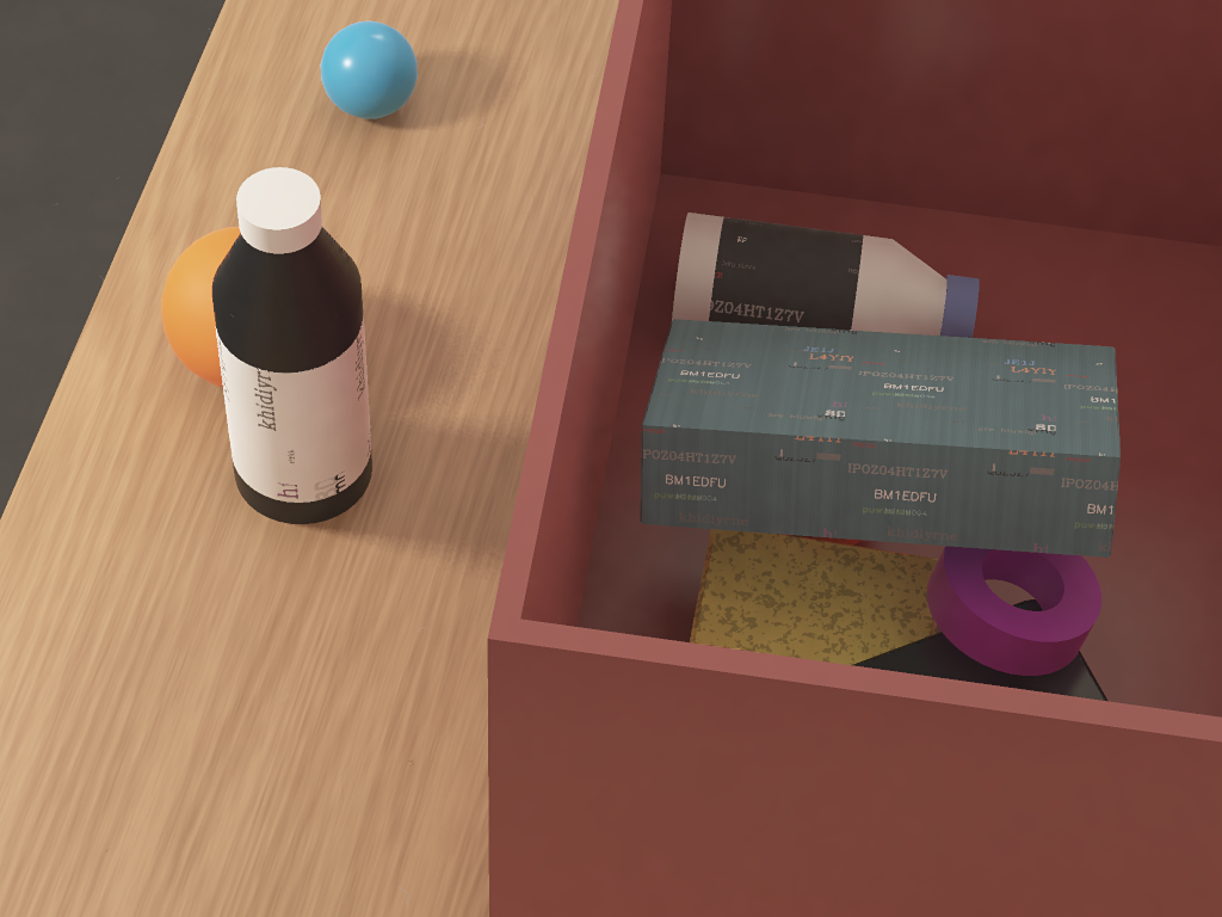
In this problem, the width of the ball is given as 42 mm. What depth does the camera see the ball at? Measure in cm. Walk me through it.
Real span ≈ 4.2 cm (your figure)
Endpoints: (321, 70), (417, 70)
Span in the image = 417 − 321 = 96 px
Focal length ≈ 2840 px
Distance from the camera = focal length × real span ÷ span in the image = 2840 × 4.2 ÷ 96 = 124.2 cm
